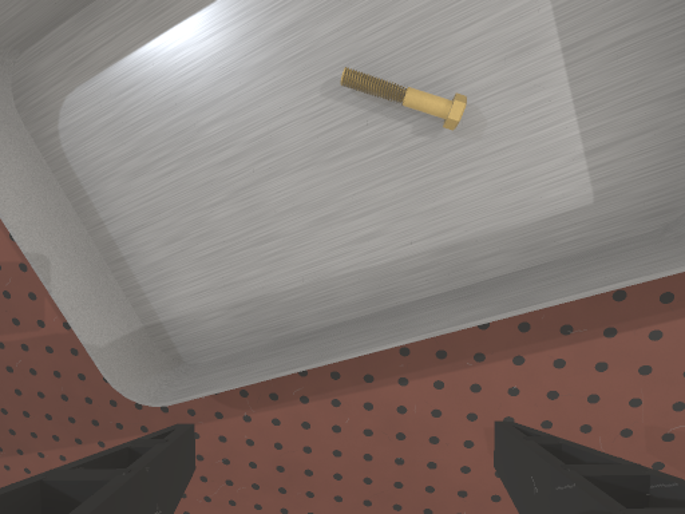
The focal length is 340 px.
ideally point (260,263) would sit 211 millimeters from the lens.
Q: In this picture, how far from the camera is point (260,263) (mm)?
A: Approximately 193 millimeters.
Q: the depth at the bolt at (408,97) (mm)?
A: Approximately 147 millimeters.
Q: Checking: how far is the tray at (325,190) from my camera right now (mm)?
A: Approximately 175 millimeters.
